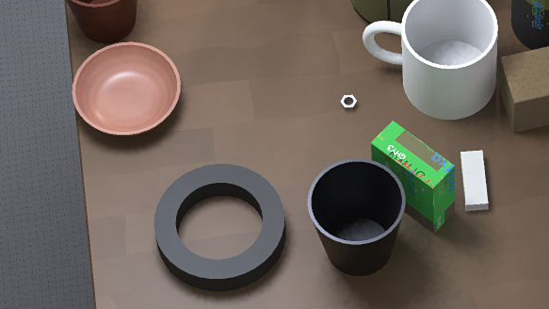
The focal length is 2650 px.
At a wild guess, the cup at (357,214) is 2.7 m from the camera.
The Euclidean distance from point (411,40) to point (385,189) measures 0.17 m.
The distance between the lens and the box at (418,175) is 2.25 m.
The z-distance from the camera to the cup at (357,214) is 2.32 m.
